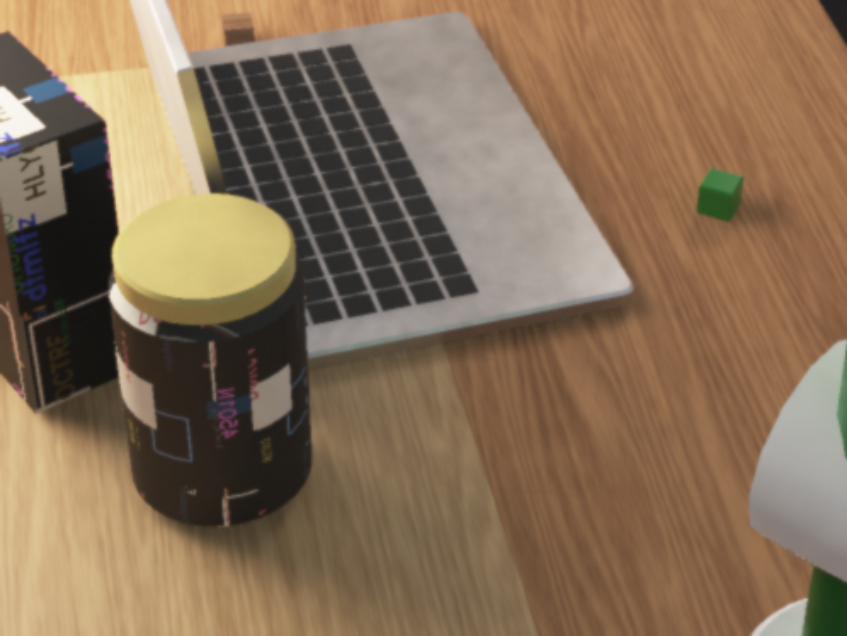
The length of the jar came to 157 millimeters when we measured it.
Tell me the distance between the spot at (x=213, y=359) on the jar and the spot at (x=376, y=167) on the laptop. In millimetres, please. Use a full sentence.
Between the spot at (x=213, y=359) on the jar and the spot at (x=376, y=167) on the laptop, the distance is 305 millimeters.
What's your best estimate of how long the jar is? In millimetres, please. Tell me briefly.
The longest visible dimension of the jar is 157 millimeters.
